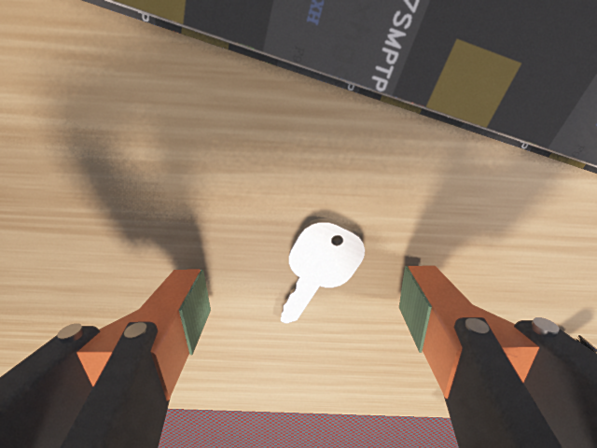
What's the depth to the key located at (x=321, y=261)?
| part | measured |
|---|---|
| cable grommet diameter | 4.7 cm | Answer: 9.1 cm
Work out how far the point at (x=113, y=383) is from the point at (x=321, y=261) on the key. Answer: 5.9 cm
